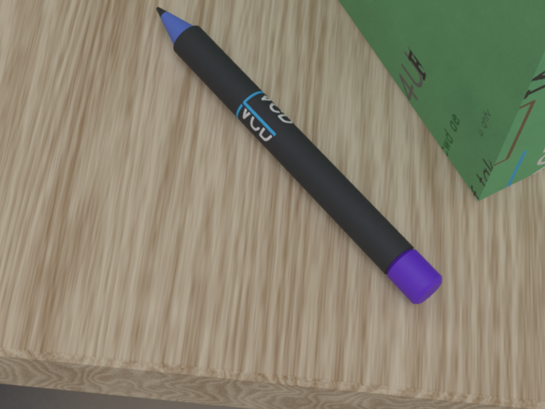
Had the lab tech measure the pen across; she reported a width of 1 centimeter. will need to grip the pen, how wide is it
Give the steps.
True size ≈ 1.0 cm (from the question)
So the width is 1.0 cm.
